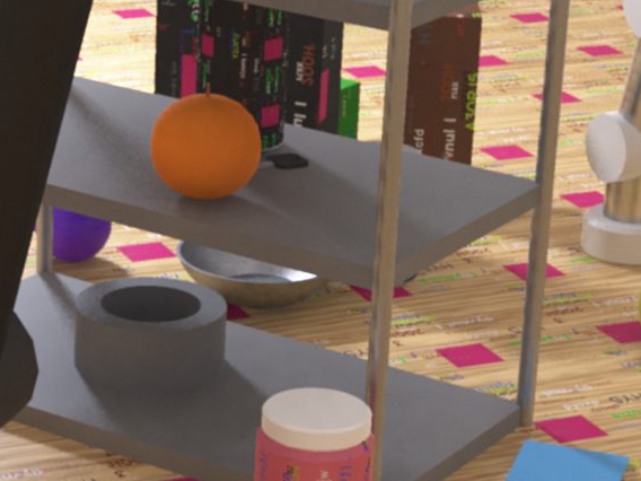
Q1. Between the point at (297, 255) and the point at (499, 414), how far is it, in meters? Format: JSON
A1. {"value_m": 0.27}

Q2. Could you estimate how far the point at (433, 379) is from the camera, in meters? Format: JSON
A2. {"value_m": 1.89}

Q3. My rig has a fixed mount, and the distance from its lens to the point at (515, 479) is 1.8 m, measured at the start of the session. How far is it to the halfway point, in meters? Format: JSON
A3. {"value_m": 0.9}

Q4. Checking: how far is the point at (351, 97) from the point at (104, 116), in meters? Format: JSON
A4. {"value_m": 0.56}

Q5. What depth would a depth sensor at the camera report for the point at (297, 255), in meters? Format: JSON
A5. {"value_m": 1.68}

